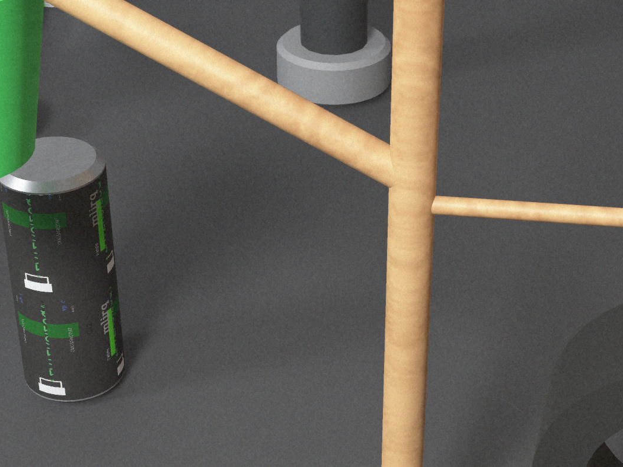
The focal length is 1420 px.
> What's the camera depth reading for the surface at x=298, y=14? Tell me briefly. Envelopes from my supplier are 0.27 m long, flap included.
Estimated at 1.171 m.
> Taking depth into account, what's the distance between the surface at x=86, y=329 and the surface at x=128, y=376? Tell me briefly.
Somewhere around 0.055 m.
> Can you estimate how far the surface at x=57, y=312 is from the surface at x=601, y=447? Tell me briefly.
~0.294 m
